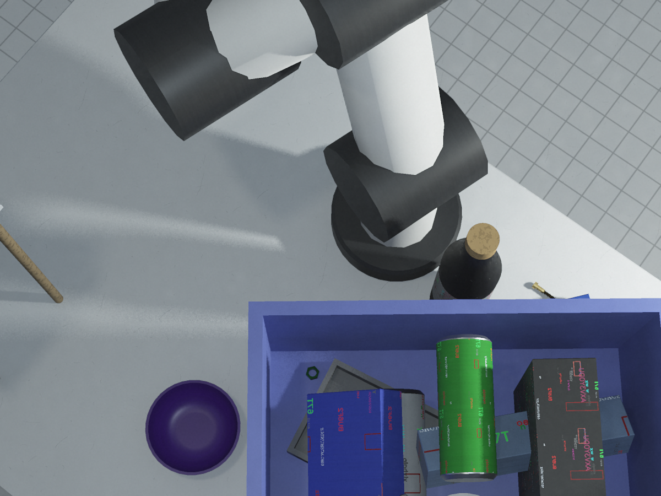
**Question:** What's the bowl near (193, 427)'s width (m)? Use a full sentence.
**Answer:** Edge to edge, the bowl near (193, 427) spans 0.098 meters.

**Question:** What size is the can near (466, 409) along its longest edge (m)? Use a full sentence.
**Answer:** Along its longest axis, the can near (466, 409) measures 0.136 meters.

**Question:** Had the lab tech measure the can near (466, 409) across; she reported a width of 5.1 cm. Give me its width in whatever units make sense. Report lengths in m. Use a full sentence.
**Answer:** The width across the can near (466, 409) works out to 0.051 meters.

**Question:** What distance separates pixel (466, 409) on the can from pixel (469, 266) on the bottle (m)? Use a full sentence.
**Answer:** Measured in 3D, the distance from pixel (466, 409) on the can to pixel (469, 266) on the bottle is 0.129 meters.

